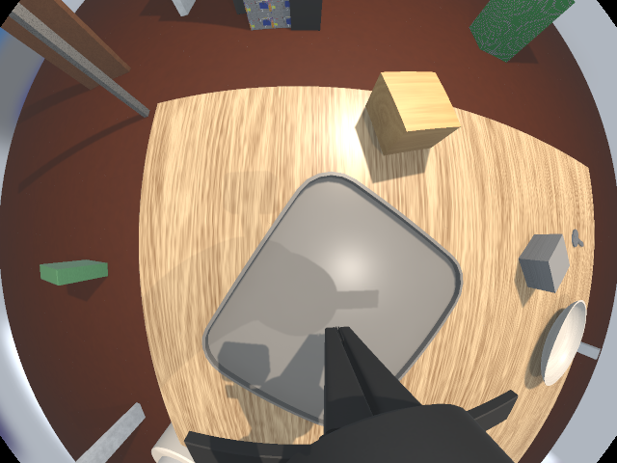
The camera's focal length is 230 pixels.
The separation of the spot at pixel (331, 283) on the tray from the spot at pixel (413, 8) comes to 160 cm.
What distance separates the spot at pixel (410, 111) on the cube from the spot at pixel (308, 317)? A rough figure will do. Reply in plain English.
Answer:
Between the spot at pixel (410, 111) on the cube and the spot at pixel (308, 317), the distance is 13 cm.
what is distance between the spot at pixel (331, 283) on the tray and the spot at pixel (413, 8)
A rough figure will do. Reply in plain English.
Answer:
The direct distance between the spot at pixel (331, 283) on the tray and the spot at pixel (413, 8) works out to 160 cm.
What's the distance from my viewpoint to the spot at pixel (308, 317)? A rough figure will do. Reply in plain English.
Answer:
The range from the camera to the spot at pixel (308, 317) is 13 cm.
